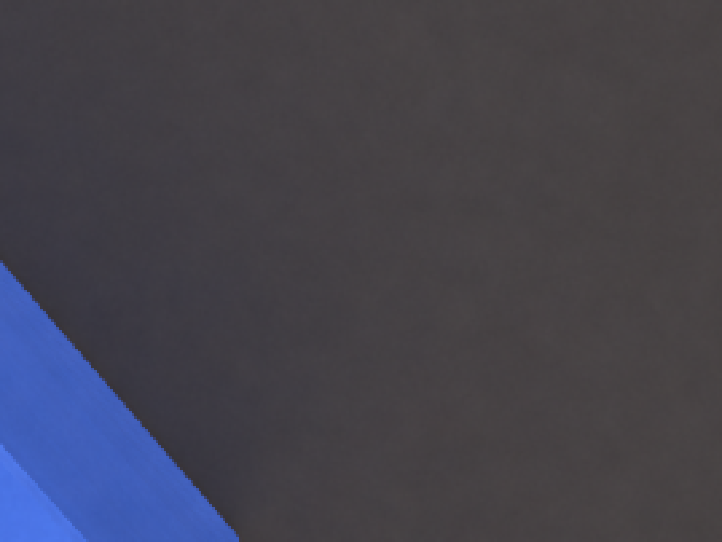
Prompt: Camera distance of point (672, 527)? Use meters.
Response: 0.164

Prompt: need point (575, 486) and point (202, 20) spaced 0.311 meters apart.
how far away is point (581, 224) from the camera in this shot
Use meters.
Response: 0.154

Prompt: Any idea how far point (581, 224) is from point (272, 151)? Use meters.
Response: 0.043

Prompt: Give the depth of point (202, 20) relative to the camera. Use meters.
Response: 0.14

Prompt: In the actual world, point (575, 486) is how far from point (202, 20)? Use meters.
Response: 0.082

